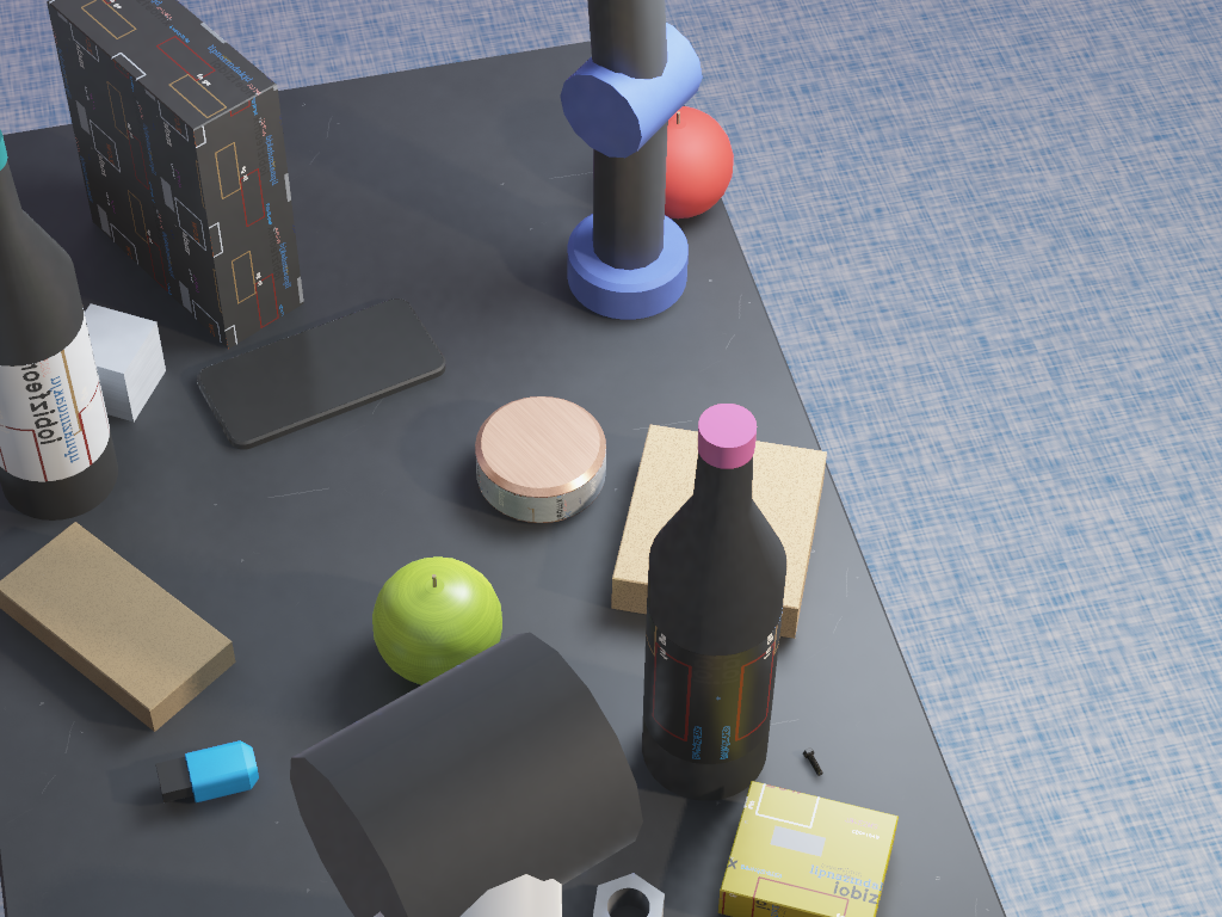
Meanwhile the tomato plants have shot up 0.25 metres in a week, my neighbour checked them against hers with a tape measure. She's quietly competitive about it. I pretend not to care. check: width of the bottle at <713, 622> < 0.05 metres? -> nope
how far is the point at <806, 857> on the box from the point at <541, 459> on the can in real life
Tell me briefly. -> Roughly 0.33 metres in a straight line.
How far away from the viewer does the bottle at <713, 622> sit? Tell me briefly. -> That's 1.35 metres.
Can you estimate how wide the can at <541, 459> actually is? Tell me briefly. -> Just about 0.08 metres.
